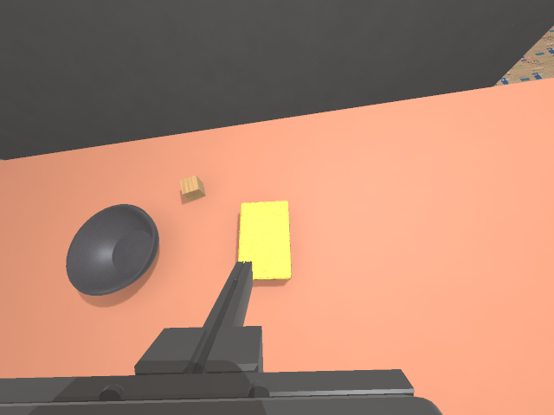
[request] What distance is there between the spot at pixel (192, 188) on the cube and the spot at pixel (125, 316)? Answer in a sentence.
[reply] I get 18.5 cm.
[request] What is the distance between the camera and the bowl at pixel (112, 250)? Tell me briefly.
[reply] 28.7 cm from the camera.
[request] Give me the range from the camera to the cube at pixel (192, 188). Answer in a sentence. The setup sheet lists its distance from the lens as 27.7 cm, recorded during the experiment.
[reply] The camera is 27.7 cm from the cube at pixel (192, 188).
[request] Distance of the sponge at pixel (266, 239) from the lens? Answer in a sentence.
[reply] That's 24.1 cm.
